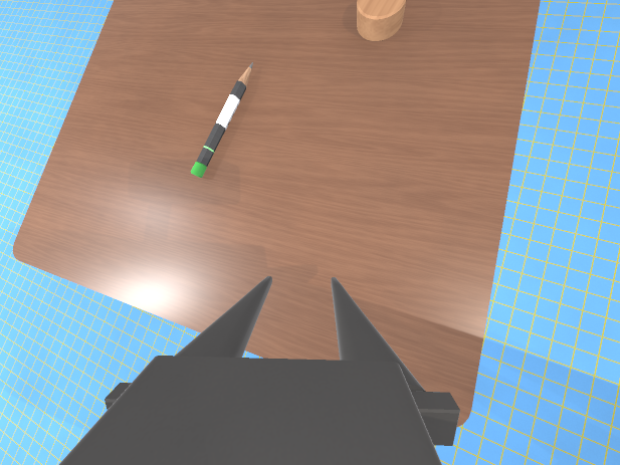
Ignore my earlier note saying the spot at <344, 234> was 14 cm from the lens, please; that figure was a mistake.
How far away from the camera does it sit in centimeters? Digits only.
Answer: 17.3
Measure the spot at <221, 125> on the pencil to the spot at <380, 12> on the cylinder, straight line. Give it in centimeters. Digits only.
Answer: 15.5
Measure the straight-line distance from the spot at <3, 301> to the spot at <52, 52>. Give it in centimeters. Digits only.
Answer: 30
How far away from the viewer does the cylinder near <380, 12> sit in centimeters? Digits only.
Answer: 17.2
